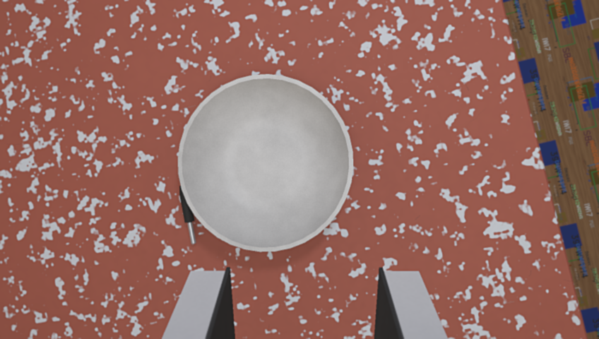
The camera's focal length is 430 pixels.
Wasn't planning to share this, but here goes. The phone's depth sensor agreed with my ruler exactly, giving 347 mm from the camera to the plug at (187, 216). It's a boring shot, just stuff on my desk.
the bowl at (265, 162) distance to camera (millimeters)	345
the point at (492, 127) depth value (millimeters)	333
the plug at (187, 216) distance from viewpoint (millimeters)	347
